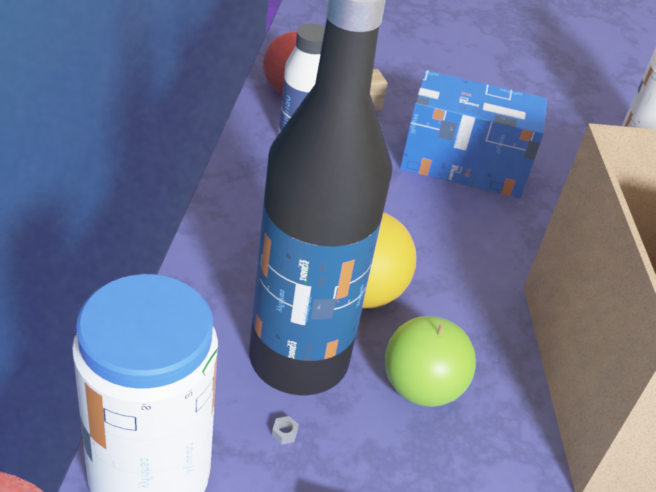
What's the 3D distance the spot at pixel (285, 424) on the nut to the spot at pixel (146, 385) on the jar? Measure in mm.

179 millimetres

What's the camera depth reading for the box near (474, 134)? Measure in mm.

803 millimetres

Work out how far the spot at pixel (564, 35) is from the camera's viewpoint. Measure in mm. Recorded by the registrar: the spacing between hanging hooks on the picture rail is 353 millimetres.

1074 millimetres

